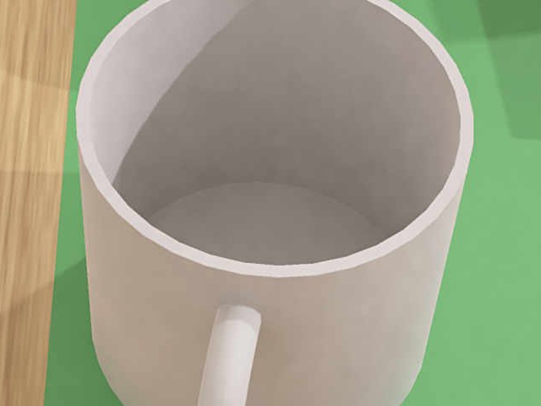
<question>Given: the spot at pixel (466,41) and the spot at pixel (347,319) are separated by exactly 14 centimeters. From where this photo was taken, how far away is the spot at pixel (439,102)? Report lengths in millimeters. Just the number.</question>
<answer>335</answer>
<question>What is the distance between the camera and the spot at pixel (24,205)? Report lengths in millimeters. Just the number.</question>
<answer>393</answer>
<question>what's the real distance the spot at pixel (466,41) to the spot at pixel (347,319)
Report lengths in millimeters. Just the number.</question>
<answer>140</answer>
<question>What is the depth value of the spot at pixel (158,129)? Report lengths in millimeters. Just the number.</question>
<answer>366</answer>
